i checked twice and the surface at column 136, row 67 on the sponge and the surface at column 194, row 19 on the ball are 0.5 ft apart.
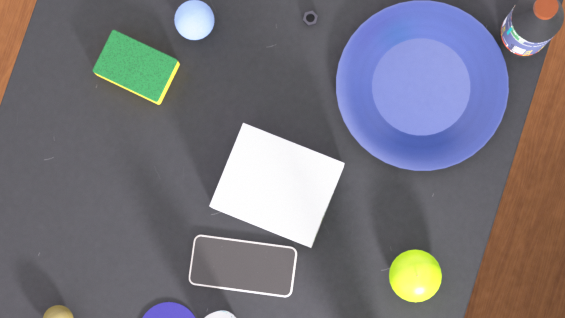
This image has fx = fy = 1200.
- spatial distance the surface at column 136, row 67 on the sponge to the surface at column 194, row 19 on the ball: 0.5 ft
